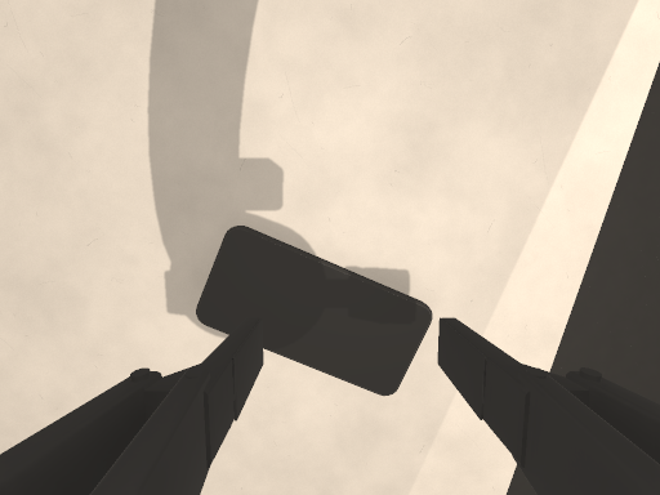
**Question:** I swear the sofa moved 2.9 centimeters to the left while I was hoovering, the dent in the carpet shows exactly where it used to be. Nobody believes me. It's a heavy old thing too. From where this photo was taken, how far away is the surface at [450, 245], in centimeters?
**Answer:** roughly 17 cm

